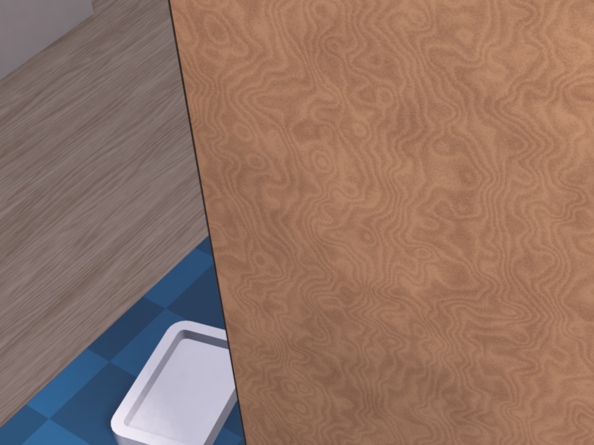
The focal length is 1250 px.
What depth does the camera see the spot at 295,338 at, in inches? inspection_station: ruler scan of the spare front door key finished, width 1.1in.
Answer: Approximately 20.6in.
